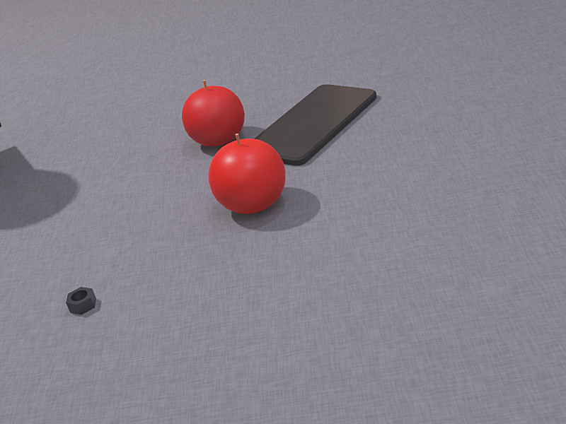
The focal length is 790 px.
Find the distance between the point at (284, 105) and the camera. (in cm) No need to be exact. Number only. 84
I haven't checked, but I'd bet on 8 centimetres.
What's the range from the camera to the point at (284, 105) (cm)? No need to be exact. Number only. 84
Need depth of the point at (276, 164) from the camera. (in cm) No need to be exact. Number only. 65
